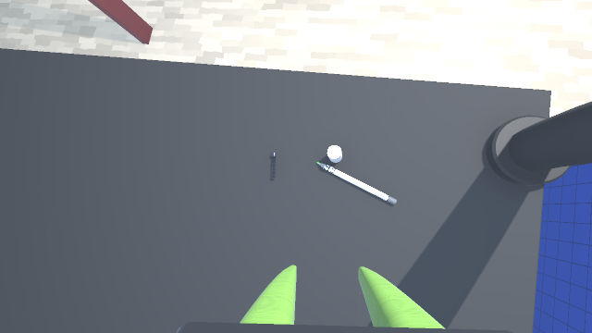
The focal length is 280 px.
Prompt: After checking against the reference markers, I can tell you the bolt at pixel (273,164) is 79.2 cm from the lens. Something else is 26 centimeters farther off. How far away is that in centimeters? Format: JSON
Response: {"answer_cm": 105.2}

